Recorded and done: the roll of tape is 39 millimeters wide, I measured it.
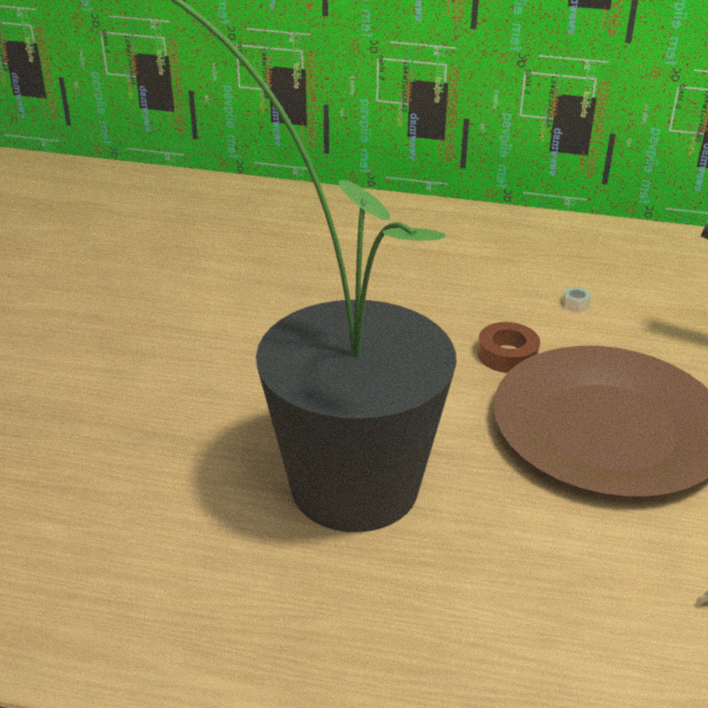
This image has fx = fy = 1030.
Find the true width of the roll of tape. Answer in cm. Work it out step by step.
Real span ≈ 3.9 cm, as given
Answer: 3.9 cm
